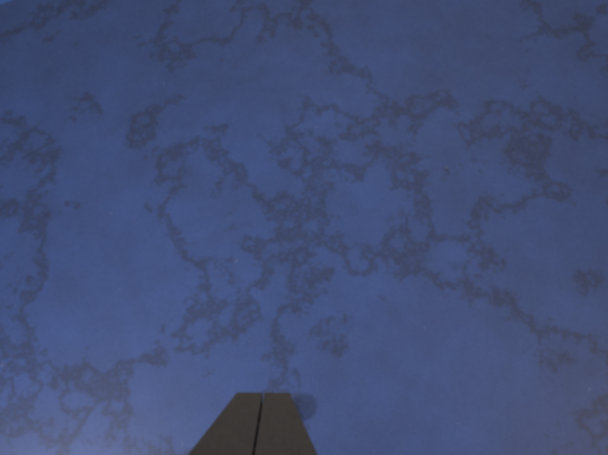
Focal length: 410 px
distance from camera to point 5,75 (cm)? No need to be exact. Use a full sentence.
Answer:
The camera depth at point 5,75 is 55 centimetres.
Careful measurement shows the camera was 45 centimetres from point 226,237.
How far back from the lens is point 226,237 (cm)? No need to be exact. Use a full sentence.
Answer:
The z-distance from the camera to point 226,237 is 45 centimetres.
